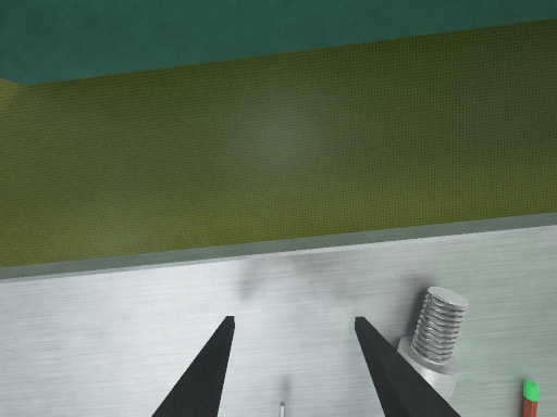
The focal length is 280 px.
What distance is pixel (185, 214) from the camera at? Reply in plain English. Roughly 91.4cm from the viewpoint.
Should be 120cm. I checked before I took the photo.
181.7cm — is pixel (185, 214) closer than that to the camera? Yes
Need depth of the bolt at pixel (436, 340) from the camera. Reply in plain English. The camera is 19.4cm from the bolt at pixel (436, 340).
